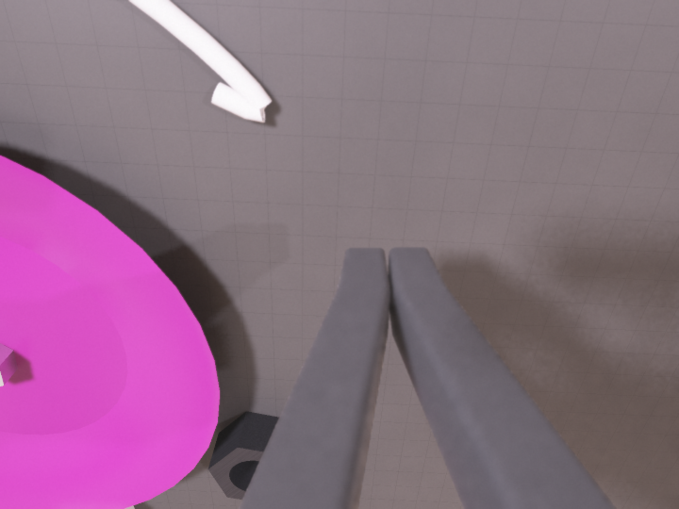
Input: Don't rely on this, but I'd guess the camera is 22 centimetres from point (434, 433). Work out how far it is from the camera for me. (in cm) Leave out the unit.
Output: 8.5
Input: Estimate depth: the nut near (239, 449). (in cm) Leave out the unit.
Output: 21
